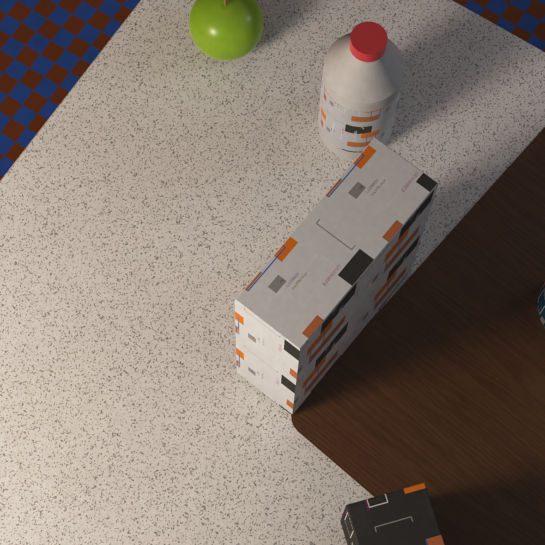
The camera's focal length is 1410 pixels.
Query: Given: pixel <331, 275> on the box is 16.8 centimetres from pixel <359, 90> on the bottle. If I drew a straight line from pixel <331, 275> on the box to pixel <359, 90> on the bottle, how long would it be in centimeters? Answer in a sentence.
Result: The direct distance between pixel <331, 275> on the box and pixel <359, 90> on the bottle works out to 16.8 centimetres.
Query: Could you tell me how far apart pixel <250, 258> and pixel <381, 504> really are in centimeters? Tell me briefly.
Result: As the crow flies, pixel <250, 258> to pixel <381, 504> is 21.7 centimetres.
